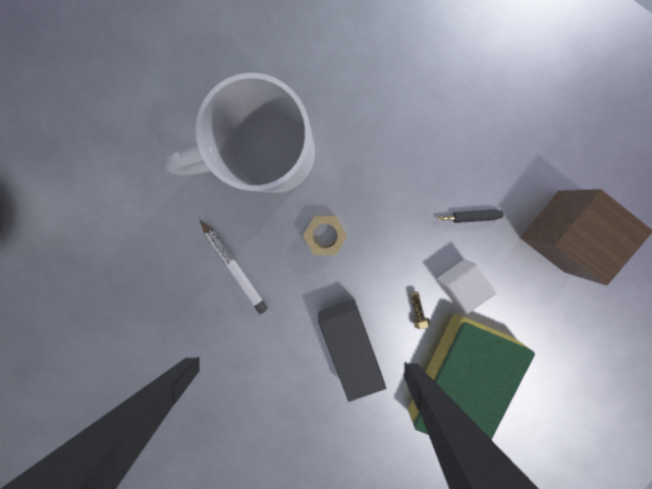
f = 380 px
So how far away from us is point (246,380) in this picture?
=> ~34.7 cm.
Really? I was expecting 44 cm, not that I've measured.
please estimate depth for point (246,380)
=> ~34.7 cm.
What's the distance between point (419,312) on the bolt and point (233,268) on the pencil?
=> ~16.5 cm.
